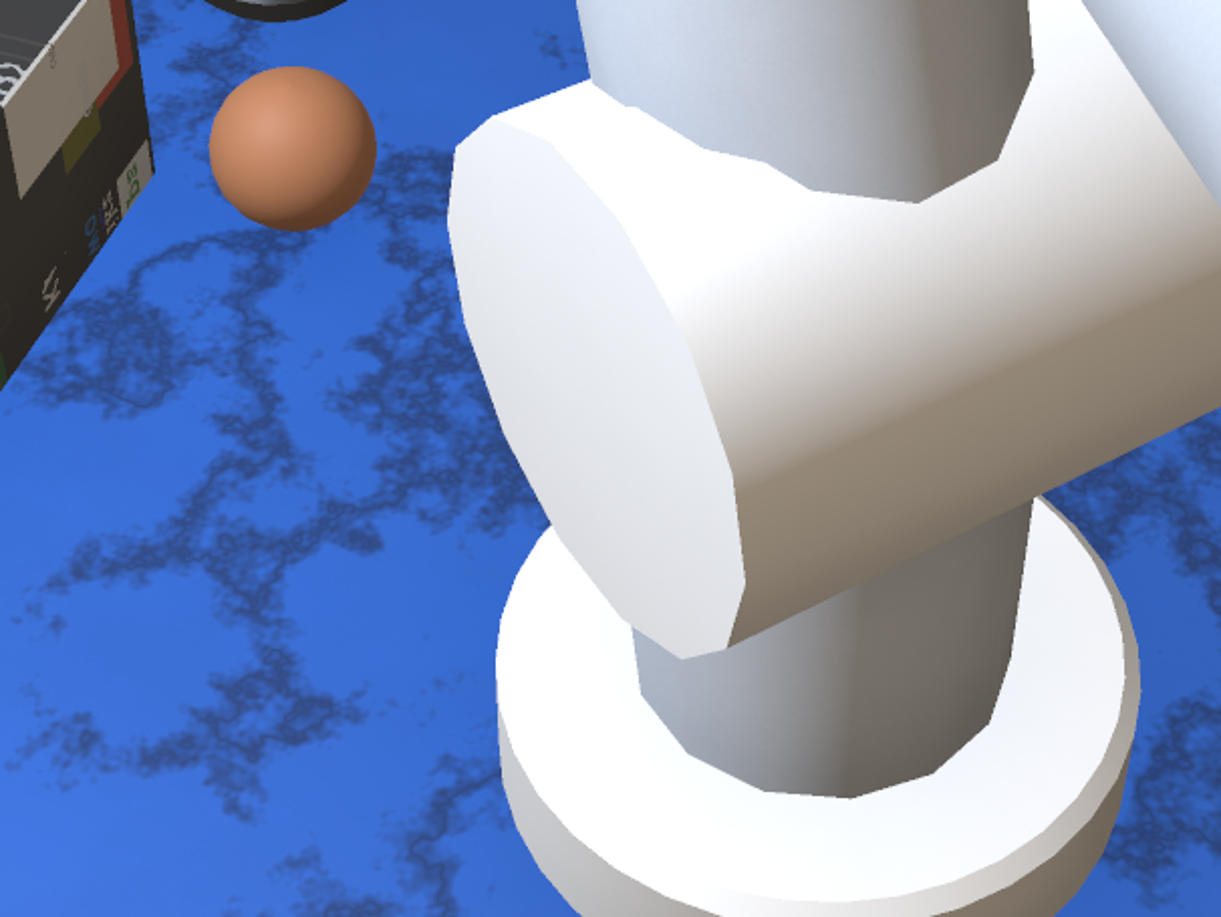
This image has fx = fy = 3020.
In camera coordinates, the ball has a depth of 30.1 inches.
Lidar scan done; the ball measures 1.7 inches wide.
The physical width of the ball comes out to 1.7 inches.
